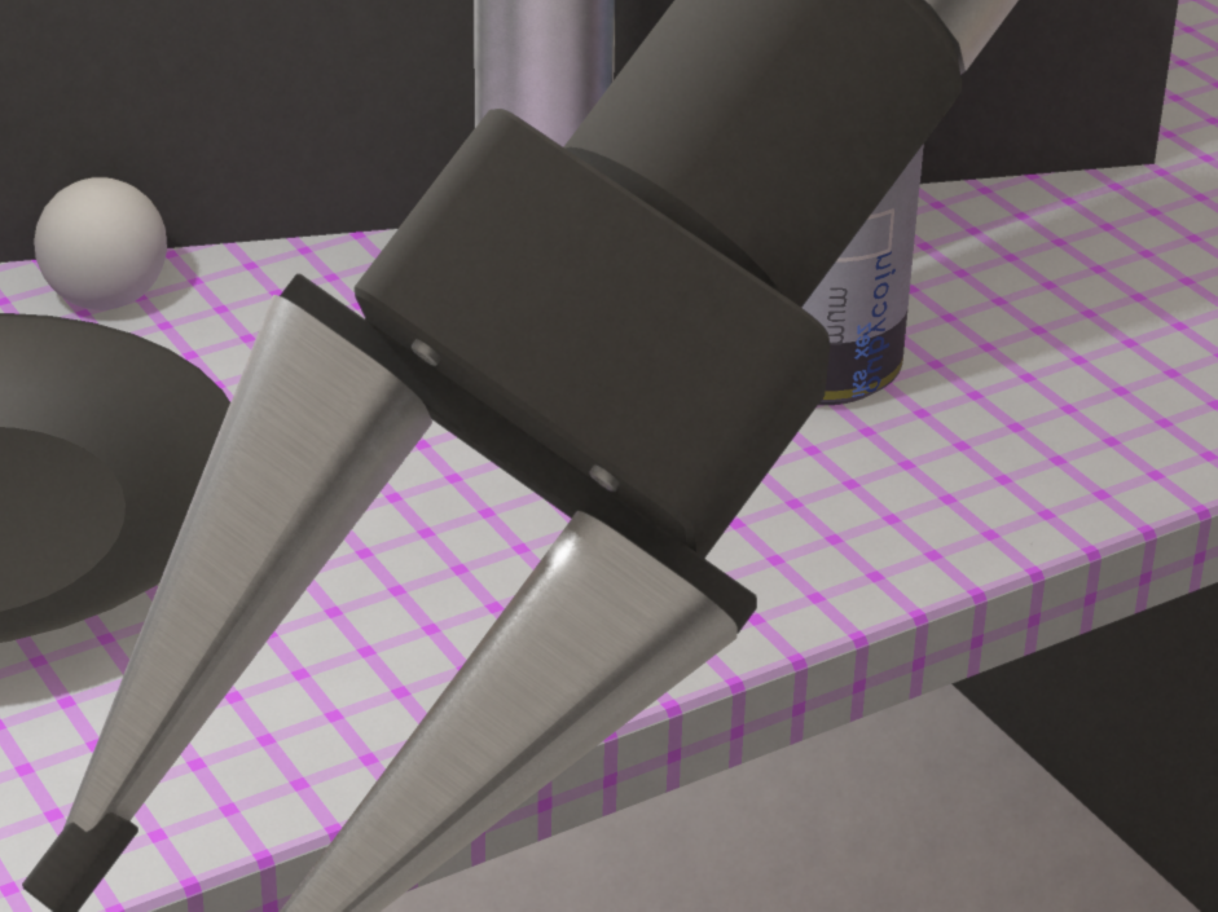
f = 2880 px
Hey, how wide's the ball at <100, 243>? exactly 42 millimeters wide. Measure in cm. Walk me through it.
Actual size ≈ 4.2 cm (your figure)
There's nothing to calculate: the width is 4.2 cm.
